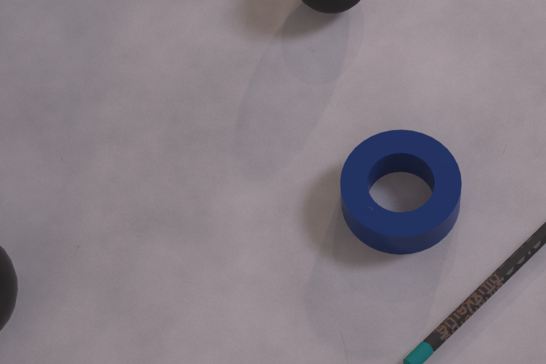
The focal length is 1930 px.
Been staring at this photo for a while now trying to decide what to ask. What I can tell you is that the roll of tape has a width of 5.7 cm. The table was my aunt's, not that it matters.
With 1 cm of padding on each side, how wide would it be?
7.7 cm

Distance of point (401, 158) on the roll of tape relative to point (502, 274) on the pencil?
7.6 cm

